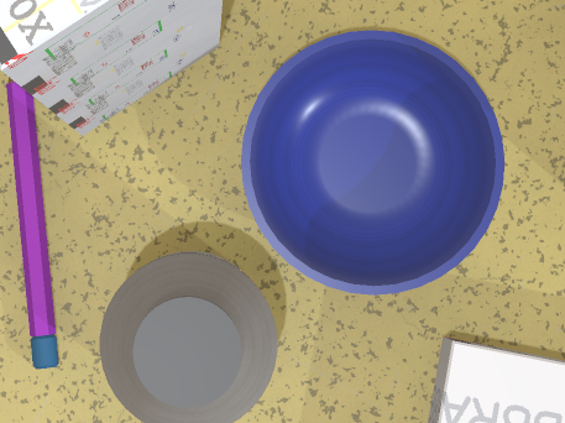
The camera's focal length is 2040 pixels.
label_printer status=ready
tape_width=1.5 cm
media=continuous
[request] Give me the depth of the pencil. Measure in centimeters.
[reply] 70 centimeters
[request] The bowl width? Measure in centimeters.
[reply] 8.8 centimeters
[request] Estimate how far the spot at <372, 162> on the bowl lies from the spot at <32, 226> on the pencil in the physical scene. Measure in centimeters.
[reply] 11.9 centimeters
